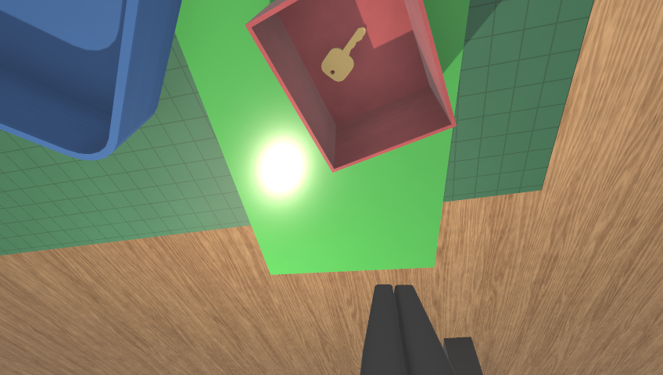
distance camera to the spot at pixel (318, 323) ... 178.9 centimeters
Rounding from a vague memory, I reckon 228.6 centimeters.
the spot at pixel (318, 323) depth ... 178.9 centimeters
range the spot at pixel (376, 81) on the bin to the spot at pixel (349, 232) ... 20.9 centimeters
